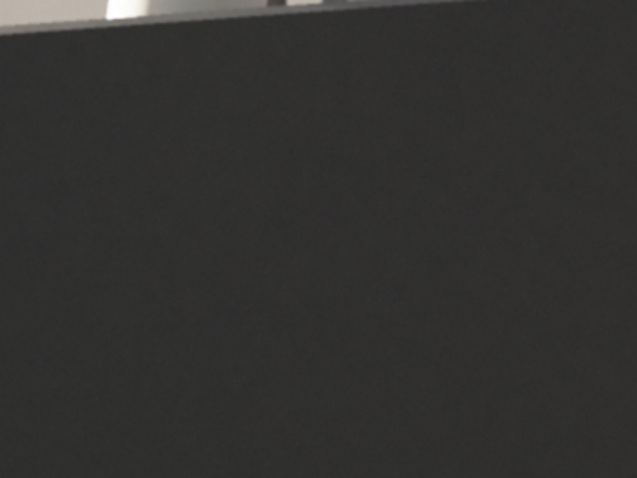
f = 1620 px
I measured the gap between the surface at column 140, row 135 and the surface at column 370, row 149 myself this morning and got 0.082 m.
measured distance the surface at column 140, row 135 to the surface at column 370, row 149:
0.082 m
